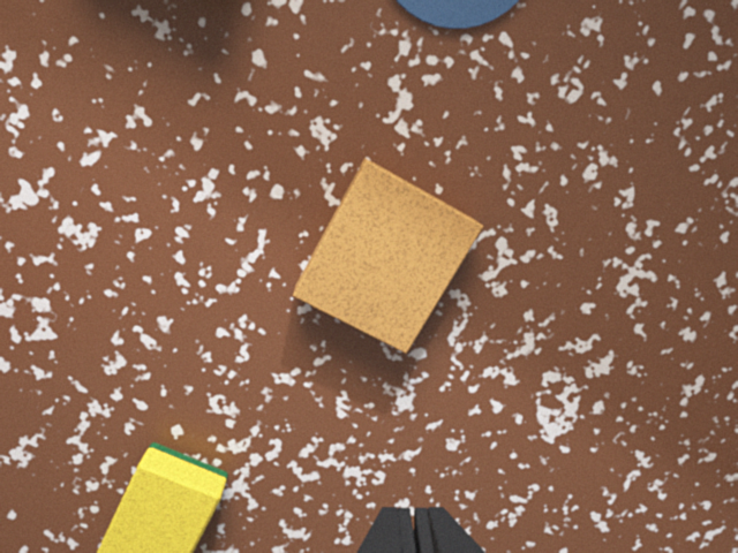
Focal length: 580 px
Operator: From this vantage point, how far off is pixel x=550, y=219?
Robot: approx. 37.3 cm
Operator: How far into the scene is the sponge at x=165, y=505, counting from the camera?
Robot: approx. 38.4 cm
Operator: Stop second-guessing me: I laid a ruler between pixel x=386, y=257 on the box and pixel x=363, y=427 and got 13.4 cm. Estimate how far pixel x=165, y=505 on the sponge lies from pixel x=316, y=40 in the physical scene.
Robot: approx. 31.3 cm
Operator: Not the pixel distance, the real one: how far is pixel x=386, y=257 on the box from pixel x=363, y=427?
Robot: 13.4 cm
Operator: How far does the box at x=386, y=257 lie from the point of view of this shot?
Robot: approx. 34.8 cm
